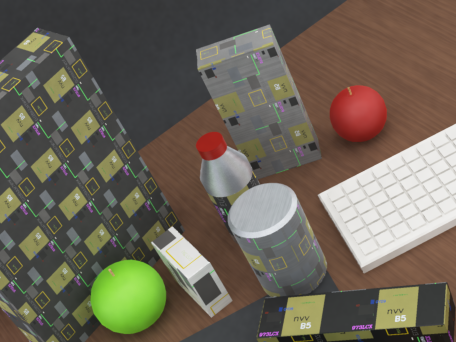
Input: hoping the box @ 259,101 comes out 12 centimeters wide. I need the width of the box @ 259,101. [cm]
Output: 9.1
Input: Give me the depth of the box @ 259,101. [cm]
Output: 114.1
